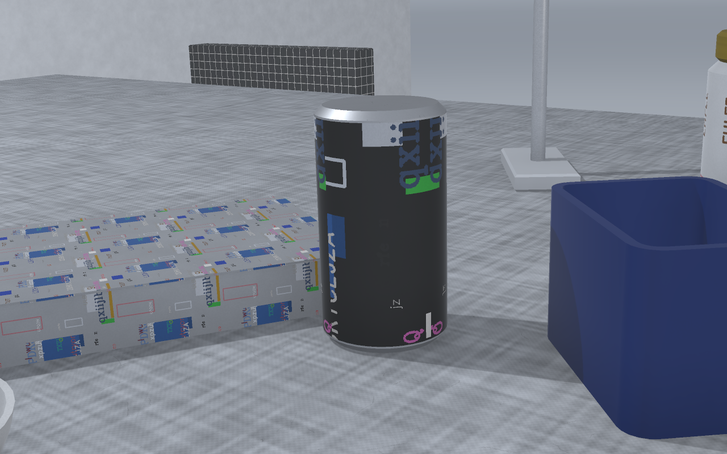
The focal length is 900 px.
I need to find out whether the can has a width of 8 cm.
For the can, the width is 6.4 cm.
